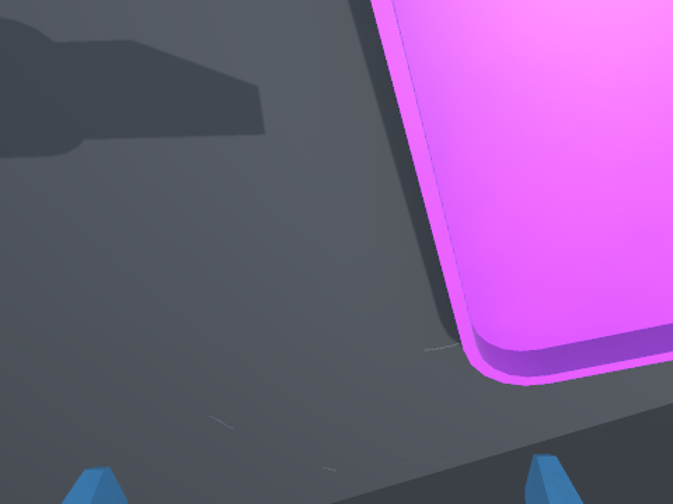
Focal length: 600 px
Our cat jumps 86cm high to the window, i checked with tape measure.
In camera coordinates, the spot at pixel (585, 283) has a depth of 24.1cm.
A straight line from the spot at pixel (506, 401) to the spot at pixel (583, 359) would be 5.4cm long.
